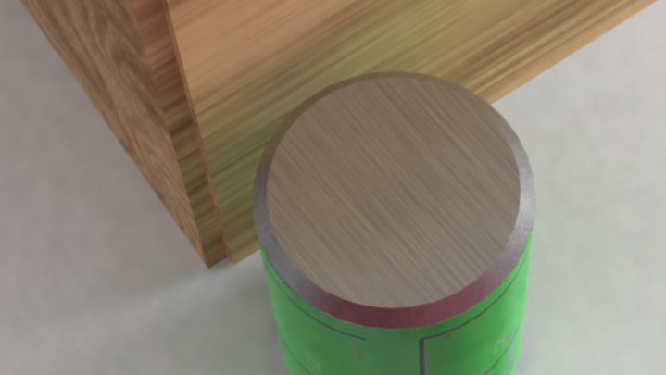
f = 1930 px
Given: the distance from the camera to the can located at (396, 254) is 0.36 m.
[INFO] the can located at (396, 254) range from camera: 0.36 m
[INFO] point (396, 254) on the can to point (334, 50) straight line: 0.052 m
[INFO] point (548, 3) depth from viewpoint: 0.435 m
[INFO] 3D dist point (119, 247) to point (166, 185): 0.027 m
